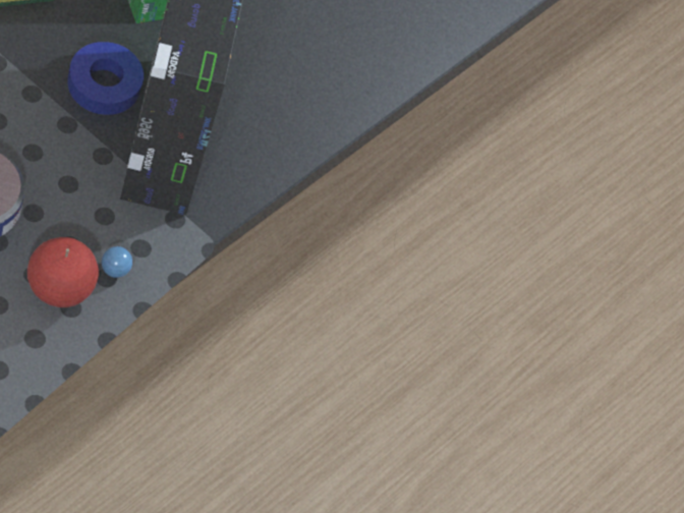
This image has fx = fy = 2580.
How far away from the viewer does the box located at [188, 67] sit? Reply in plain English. The box located at [188, 67] has a depth from the camera of 2.18 m.
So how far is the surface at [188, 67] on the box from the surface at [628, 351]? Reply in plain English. The straight-line distance between the surface at [188, 67] on the box and the surface at [628, 351] is 1.23 m.
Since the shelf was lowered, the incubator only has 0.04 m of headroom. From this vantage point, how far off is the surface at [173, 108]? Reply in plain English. The depth of the surface at [173, 108] is 2.22 m.
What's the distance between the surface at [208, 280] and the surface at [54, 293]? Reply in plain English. A straight line from the surface at [208, 280] to the surface at [54, 293] would be 0.96 m long.
